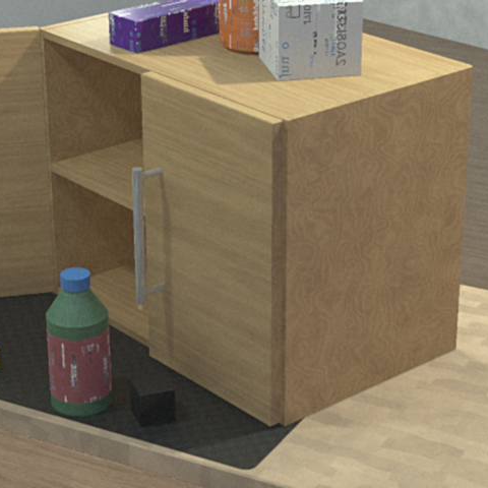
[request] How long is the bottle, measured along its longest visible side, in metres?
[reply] 0.15
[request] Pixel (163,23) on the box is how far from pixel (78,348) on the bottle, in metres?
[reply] 0.36
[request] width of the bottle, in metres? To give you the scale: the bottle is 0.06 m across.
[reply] 0.06
